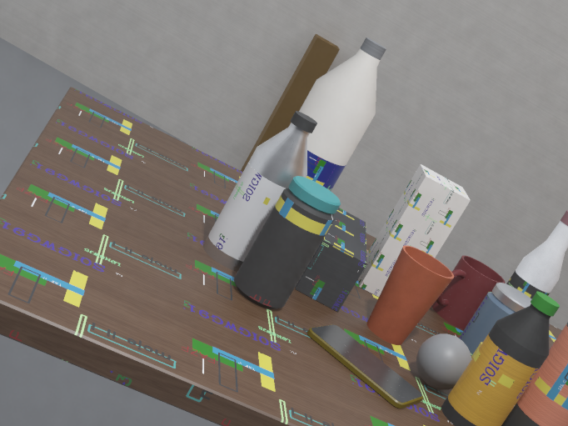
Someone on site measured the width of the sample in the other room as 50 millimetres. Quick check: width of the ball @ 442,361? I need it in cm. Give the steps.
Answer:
Depth: about 113.8 cm
Edges: (420, 346), (461, 373)
Size in the image = sqrt((461 - 420)^2 + (373 - 346)^2) = 49 px
Focal length: about 960 px
Real size = depth * size in the image / focal length = 113.8 * 49 / 960 = 5.8 cm
